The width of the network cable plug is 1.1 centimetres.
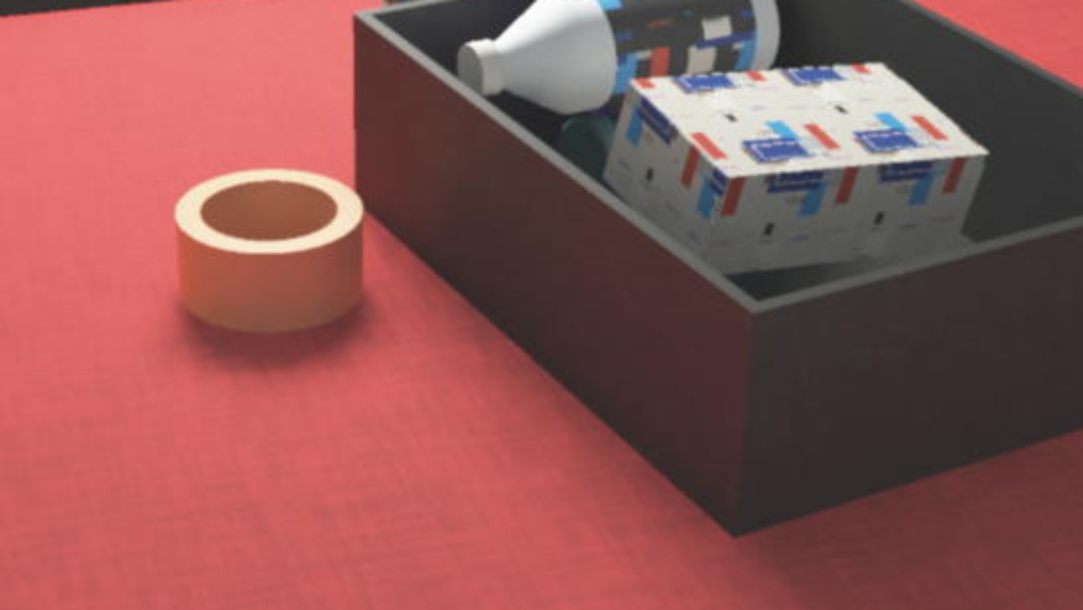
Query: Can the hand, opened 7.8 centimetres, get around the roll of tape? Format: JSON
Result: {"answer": false}
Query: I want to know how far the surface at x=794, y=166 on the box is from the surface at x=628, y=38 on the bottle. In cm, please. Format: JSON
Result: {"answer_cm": 17.6}
